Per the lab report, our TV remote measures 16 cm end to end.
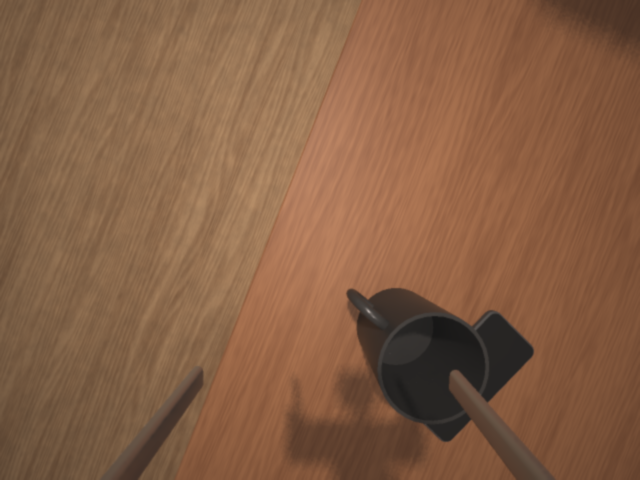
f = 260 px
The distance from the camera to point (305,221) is 29.6 cm.
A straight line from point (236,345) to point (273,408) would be 8.4 cm long.
